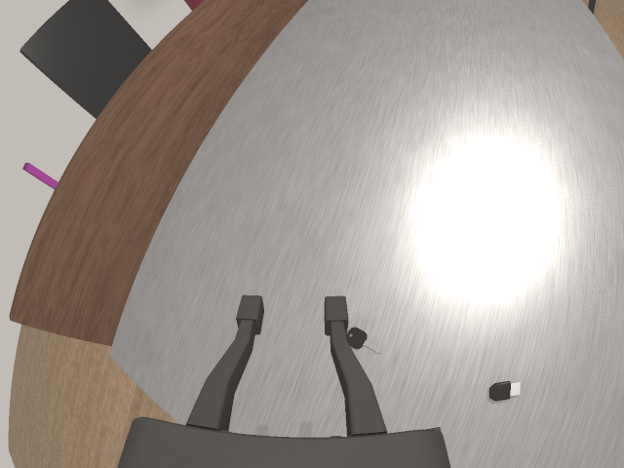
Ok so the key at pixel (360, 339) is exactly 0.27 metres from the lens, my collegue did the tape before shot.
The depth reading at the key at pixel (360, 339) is 0.27 metres.
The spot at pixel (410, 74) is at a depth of 0.393 metres.
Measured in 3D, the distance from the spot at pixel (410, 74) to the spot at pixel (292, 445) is 0.481 metres.
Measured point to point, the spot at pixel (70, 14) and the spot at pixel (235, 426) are 1.91 metres apart.
